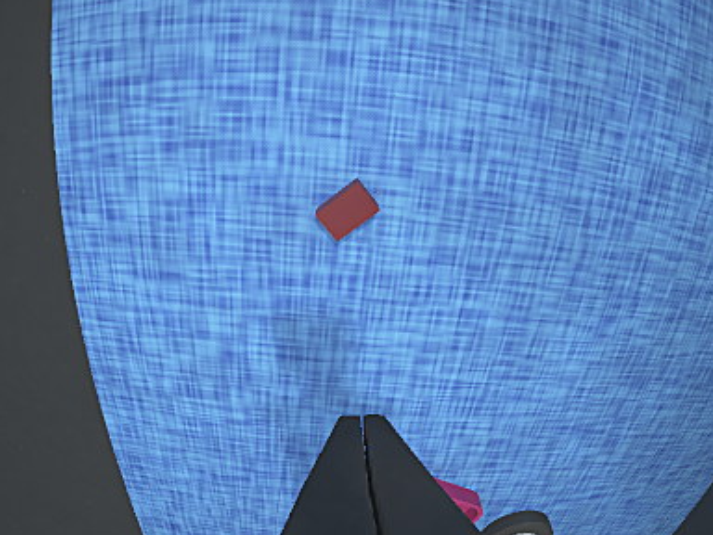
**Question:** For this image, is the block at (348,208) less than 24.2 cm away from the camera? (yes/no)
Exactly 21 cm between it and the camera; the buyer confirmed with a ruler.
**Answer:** Yes

